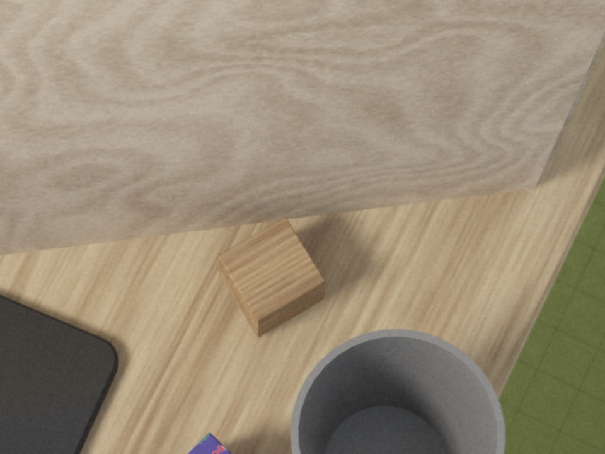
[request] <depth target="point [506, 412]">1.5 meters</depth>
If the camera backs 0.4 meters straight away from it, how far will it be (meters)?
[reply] 1.9 meters
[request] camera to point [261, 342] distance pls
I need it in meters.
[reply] 0.857 meters
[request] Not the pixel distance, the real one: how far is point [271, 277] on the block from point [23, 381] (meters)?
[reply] 0.102 meters
